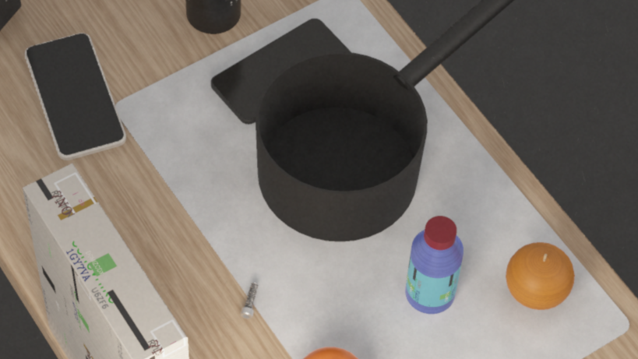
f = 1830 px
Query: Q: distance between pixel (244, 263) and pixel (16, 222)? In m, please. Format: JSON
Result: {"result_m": 0.24}
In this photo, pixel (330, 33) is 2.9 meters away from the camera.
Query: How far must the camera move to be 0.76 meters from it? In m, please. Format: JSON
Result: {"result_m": 2.14}
